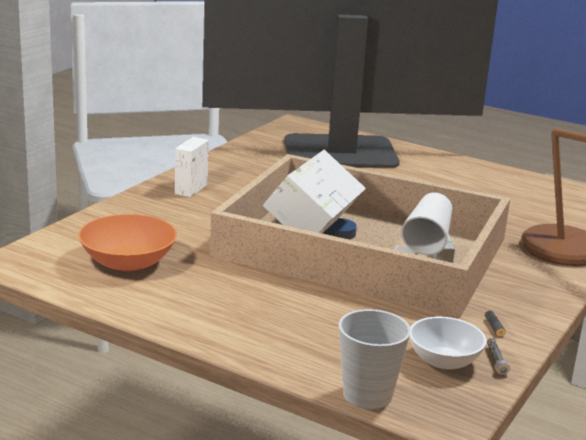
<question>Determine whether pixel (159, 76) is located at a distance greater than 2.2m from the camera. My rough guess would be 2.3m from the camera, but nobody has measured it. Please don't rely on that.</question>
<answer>yep</answer>
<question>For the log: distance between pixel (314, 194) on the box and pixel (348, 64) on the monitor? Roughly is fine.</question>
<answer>~0.5m</answer>
